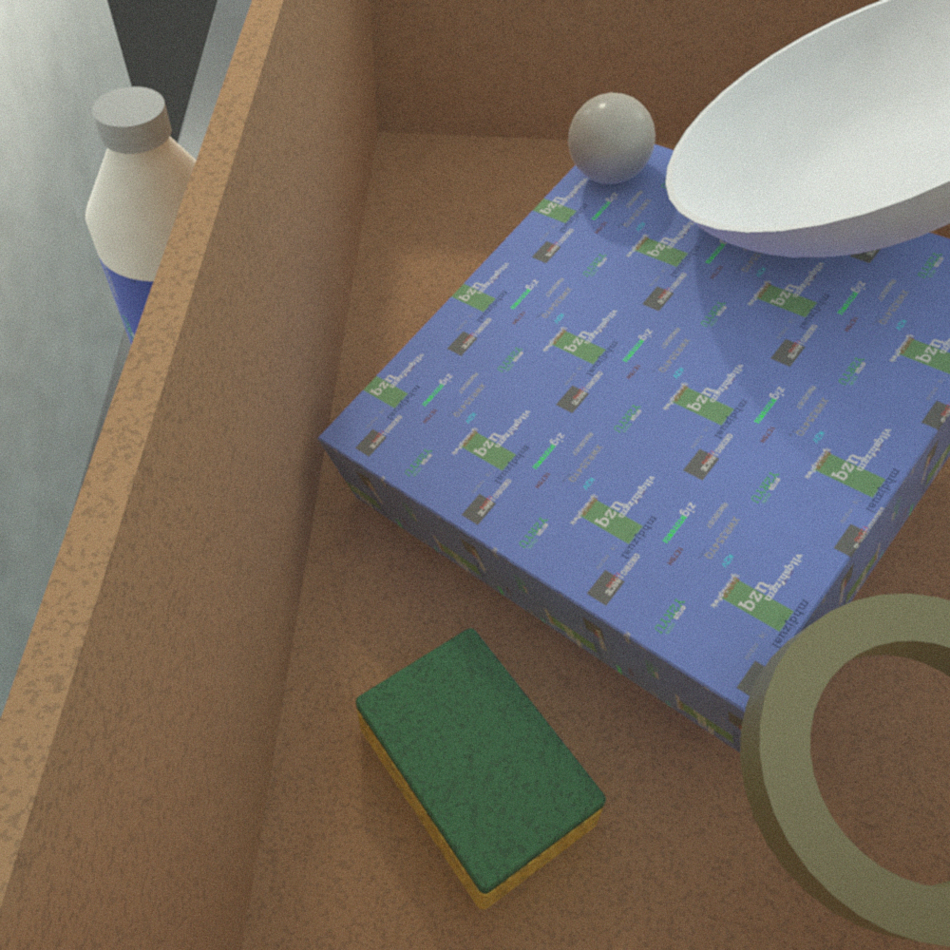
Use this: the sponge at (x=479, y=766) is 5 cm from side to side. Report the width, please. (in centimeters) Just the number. 5
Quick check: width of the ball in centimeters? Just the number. 3.3
